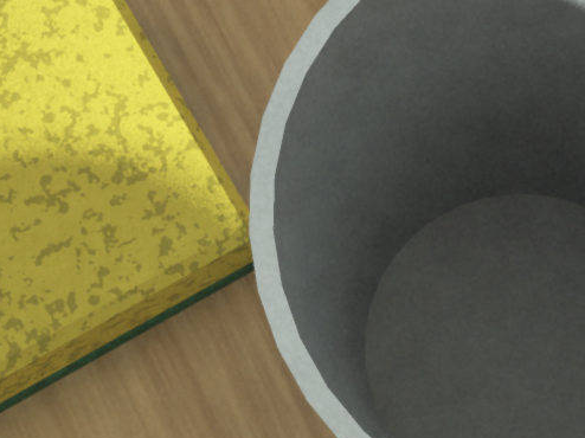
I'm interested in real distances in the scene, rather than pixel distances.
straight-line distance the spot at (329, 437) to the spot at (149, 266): 4.5 centimeters
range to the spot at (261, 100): 35.2 centimeters
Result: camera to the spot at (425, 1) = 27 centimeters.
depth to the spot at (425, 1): 27 centimeters
